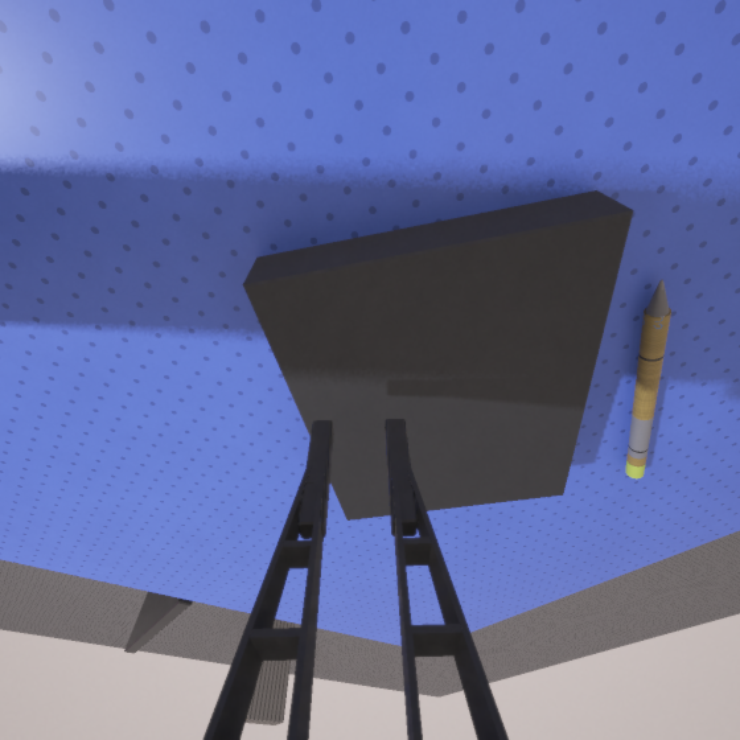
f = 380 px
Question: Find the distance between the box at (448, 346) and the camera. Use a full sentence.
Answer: The z-distance from the camera to the box at (448, 346) is 14.1cm.

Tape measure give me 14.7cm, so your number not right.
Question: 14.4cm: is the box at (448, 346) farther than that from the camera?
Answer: yes

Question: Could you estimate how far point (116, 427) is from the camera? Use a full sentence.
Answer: The z-distance from the camera to point (116, 427) is 20.9cm.

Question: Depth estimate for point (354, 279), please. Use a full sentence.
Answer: The camera is separated from point (354, 279) by 12.8cm.

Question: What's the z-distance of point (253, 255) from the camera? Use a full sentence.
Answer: The z-distance from the camera to point (253, 255) is 14.8cm.

